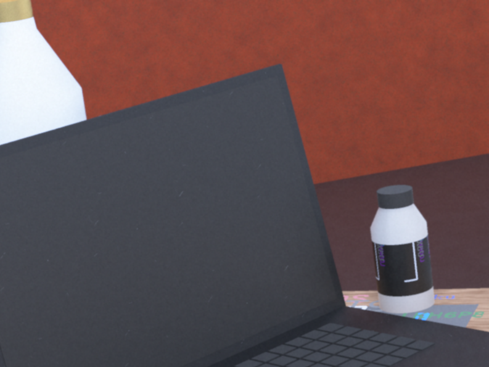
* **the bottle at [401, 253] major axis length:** 0.11 m
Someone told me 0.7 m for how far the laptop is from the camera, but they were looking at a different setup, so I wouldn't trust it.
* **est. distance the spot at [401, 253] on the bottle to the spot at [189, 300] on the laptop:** 0.2 m
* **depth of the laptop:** 1.22 m
